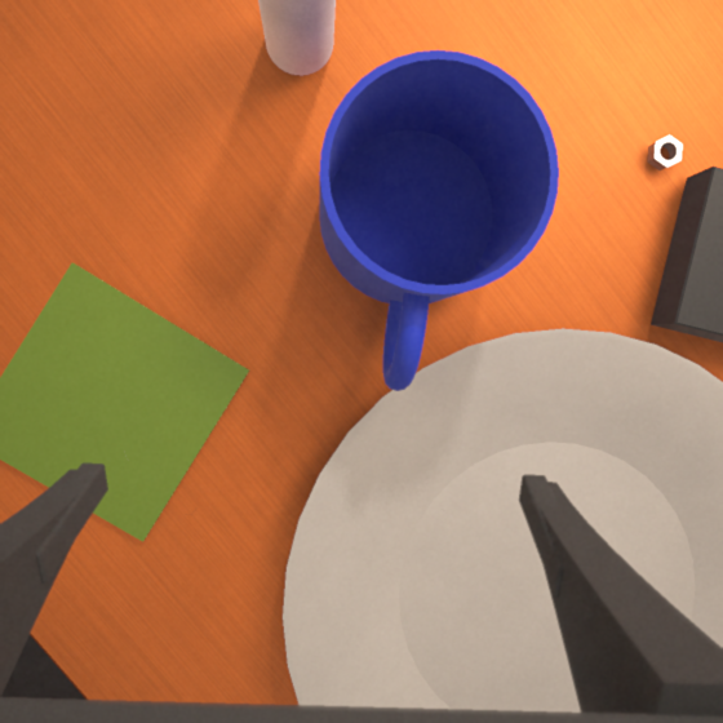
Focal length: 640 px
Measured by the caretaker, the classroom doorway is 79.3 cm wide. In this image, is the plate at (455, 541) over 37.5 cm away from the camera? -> no
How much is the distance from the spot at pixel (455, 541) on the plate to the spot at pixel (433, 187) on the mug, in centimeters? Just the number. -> 16.4
